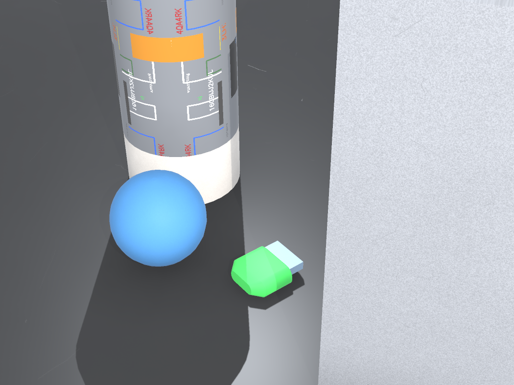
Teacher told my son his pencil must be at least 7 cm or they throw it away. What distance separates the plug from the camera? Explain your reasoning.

Physical span ≈ 3.8 cm
Endpoints: (237, 284), (295, 255)
Span in pixels = √((295 - 237)² + (284 - 255)²) = 65 px
Focal length ≈ 820 px
Depth = focal length · physical span / span in pixels = 820 · 3.8 / 65 = 47.9 cm
